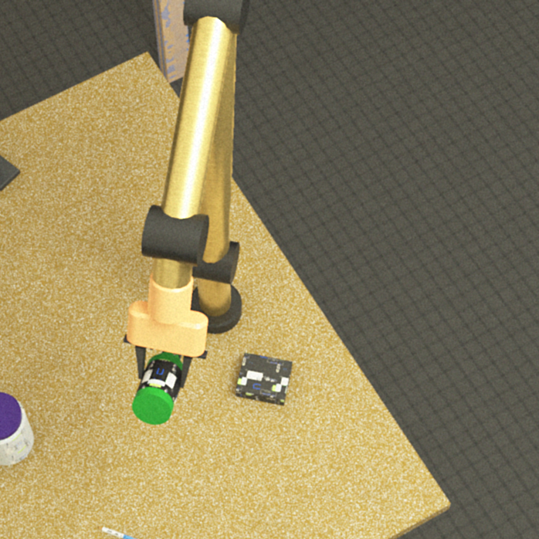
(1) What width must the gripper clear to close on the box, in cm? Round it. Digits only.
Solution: 8
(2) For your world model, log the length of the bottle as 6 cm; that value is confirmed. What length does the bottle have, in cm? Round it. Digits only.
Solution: 6
